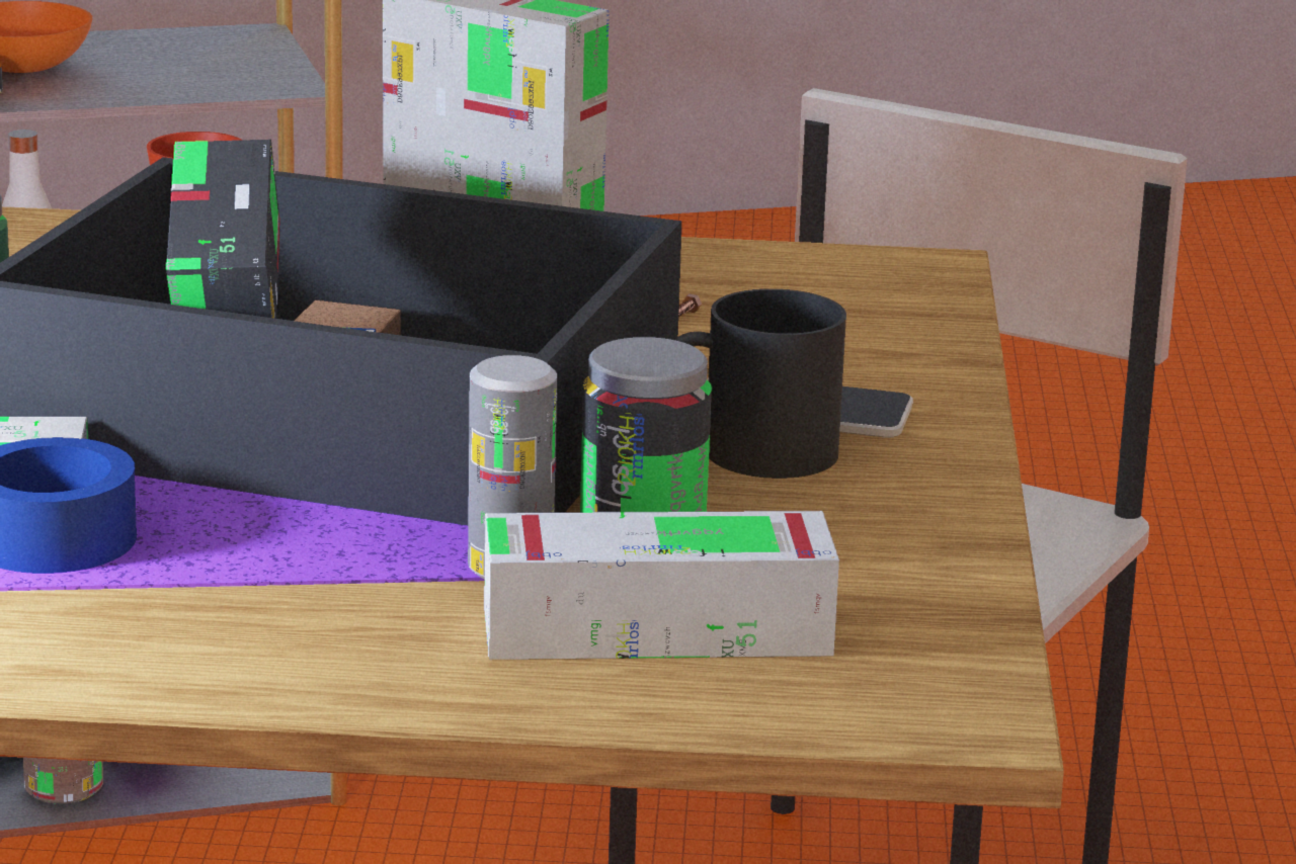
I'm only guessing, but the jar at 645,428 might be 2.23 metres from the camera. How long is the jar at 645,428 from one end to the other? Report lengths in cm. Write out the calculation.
Depth ~ 203.3 cm
Opposite edges: (644, 511), (648, 336)
Apparent size = sqrt((648 - 644)**2 + (511 - 336)**2) = 175 px
Focal length ~ 3210 px
Real size = depth * apparent size / focal length = 203.3 * 175 / 3210 = 11.1 cm
